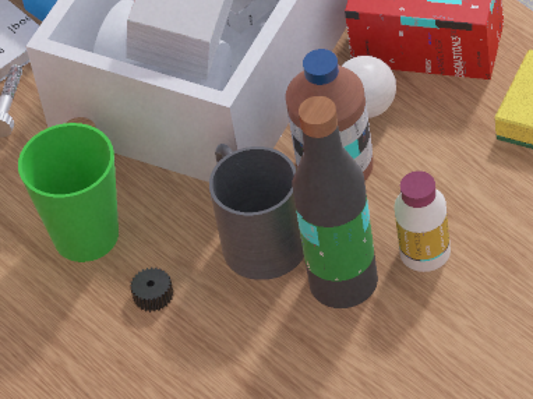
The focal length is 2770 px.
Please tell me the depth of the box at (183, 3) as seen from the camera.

7.9 feet.

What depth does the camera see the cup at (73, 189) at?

8 feet.

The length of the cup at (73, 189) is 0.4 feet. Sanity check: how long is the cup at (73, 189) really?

0.4 feet.

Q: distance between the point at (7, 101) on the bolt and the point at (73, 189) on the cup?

0.5 feet.

